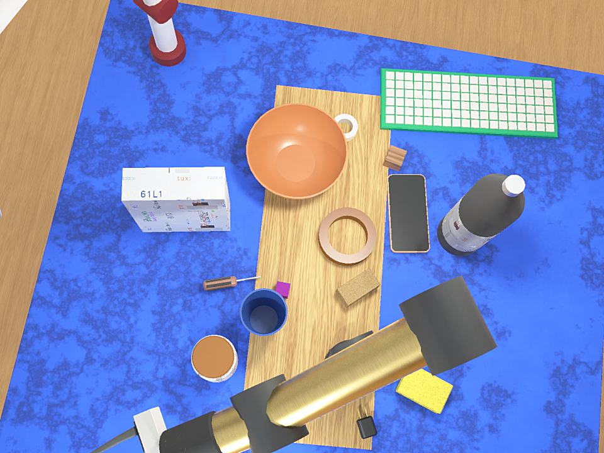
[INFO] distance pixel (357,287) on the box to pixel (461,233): 21.1 cm
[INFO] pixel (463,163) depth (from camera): 139.2 cm
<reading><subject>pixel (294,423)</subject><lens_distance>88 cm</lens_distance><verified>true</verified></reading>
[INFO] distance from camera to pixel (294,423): 88 cm
